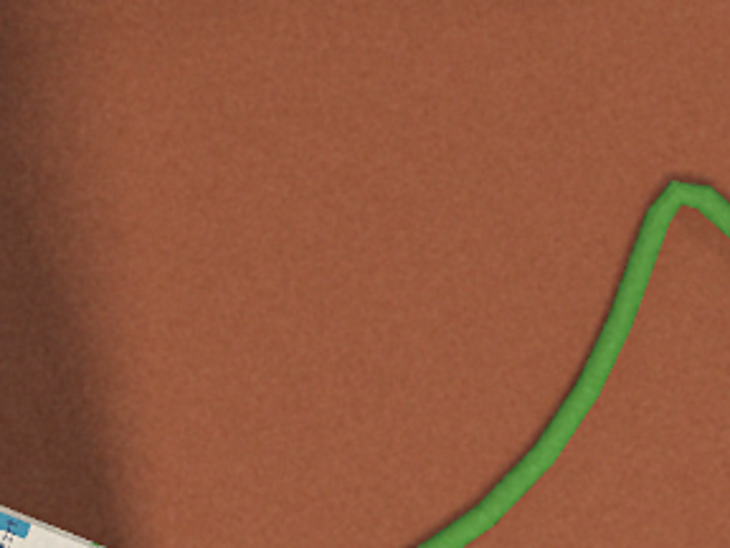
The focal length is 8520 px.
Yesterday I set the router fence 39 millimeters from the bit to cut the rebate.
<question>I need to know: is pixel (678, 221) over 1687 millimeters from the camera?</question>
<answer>no</answer>
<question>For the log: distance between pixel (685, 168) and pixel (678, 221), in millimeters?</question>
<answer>7</answer>
